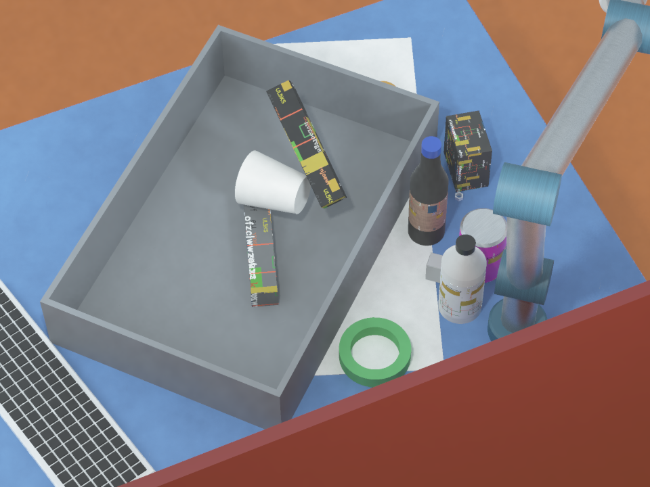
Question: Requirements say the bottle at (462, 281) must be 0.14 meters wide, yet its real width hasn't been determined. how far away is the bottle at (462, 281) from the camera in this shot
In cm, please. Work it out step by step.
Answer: True span ≈ 6.7 cm
Edges: (440, 276), (484, 281)
Apparent span = √((484 − 440)² + (281 − 276)²) = 44 px
Focal length ≈ 1850 px
Depth = focal length × true span / apparent span = 1850 × 6.7 / 44 = 281.7 cm
